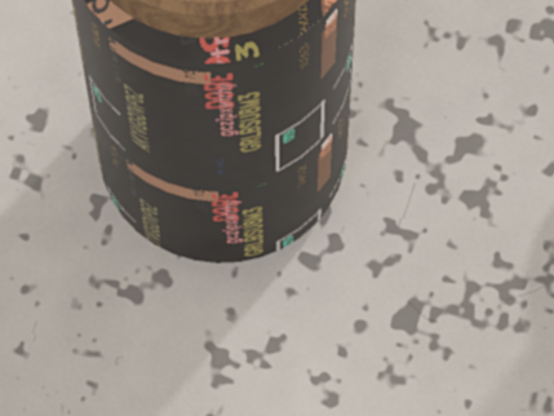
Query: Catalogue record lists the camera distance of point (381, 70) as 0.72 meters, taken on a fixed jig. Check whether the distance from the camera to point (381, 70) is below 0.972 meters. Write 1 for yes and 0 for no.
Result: 1
